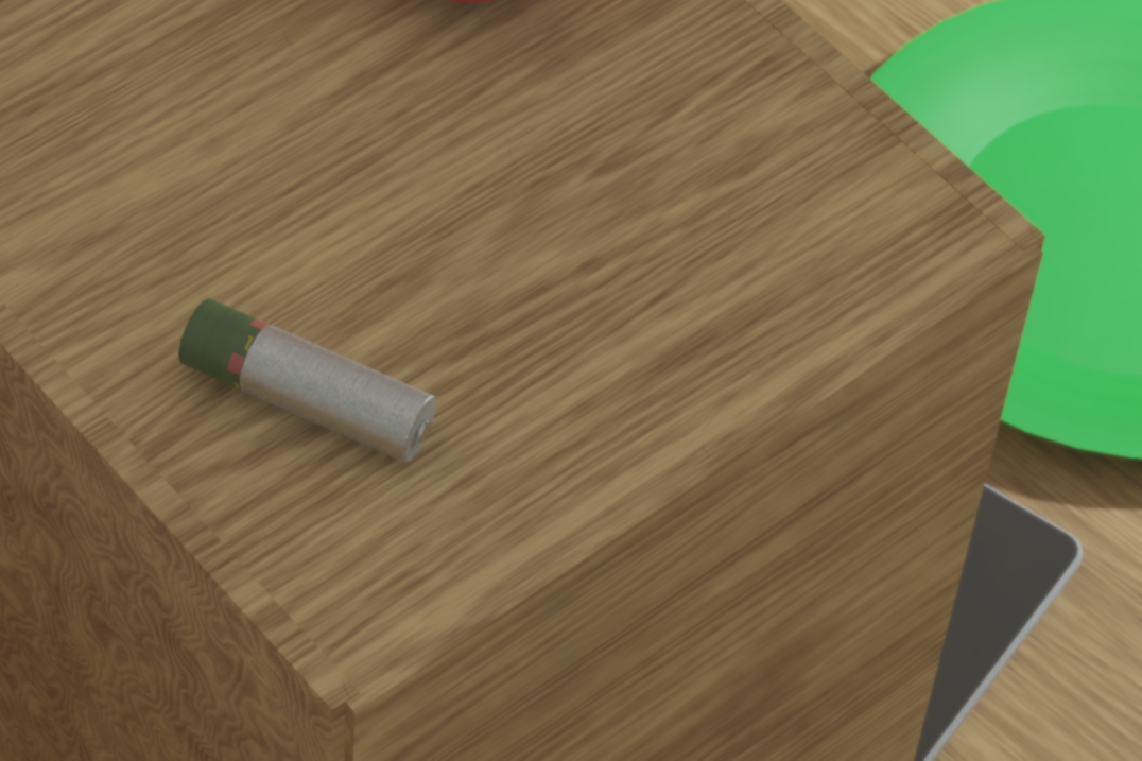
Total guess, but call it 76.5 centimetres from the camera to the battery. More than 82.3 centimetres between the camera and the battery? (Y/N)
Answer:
Y
